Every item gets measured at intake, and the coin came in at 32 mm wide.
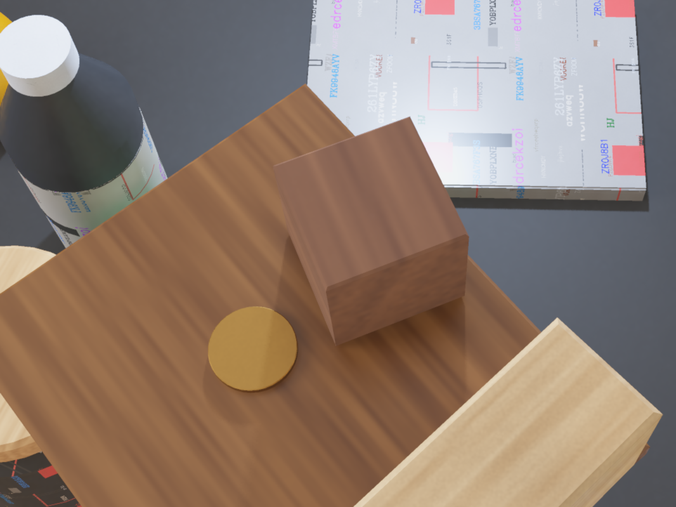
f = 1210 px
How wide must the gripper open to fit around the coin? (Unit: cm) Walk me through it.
Real size ≈ 3.2 cm (given)
No estimate is needed, so the answer is 3.2 cm.
